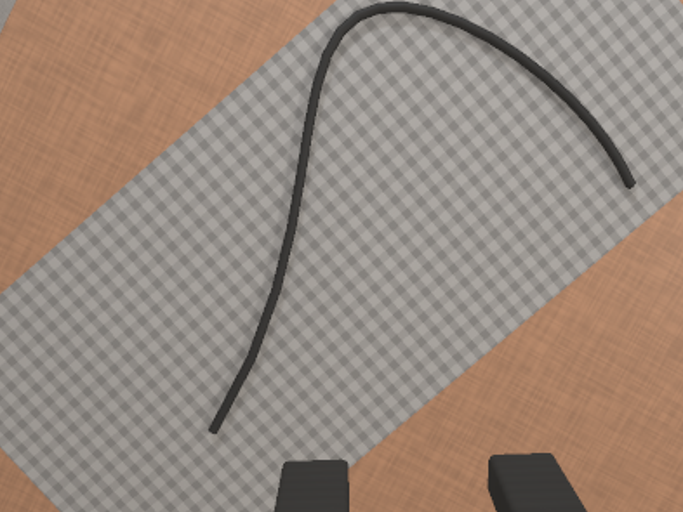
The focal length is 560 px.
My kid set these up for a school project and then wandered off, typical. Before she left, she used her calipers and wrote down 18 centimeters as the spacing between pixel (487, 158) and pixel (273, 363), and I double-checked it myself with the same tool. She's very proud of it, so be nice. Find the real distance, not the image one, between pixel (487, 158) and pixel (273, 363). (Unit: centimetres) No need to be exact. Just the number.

18

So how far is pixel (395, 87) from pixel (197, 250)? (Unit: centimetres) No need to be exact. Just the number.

15

